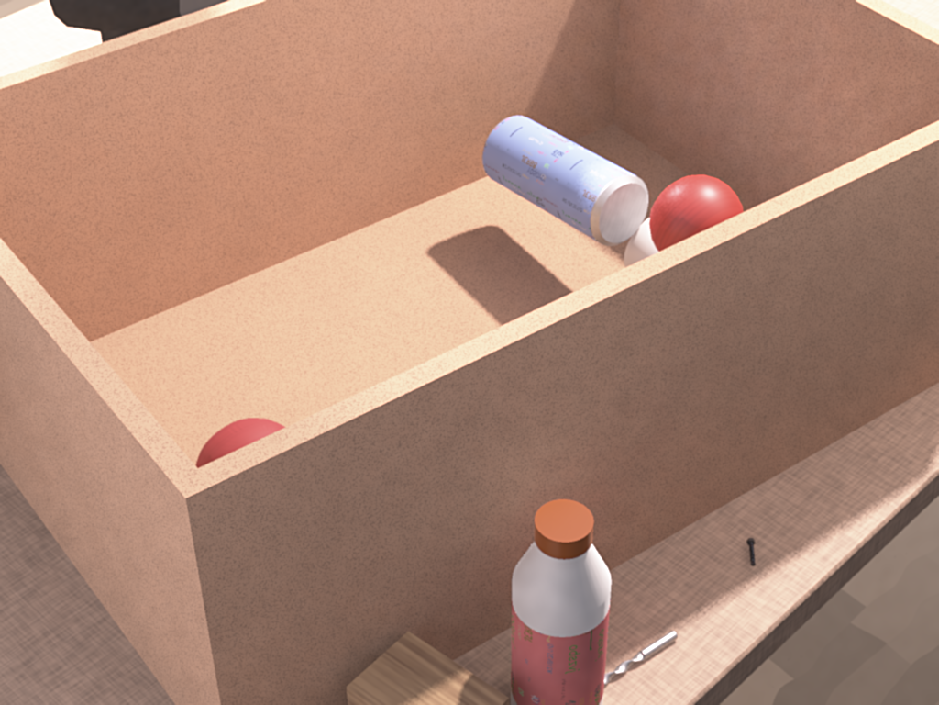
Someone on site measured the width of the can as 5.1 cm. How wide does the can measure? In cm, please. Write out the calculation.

Physical span = 5.1 cm (your figure)
No estimate is needed, so the answer is 5.1 cm.
